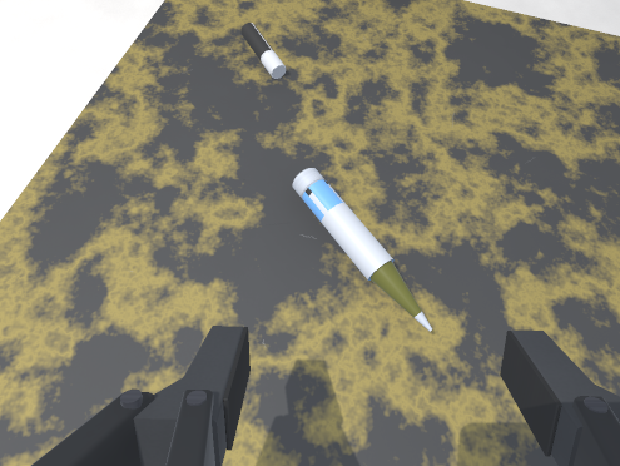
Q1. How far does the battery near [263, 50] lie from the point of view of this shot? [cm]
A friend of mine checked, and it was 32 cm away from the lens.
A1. 32 cm

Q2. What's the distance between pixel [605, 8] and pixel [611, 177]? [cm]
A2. 20.2 cm

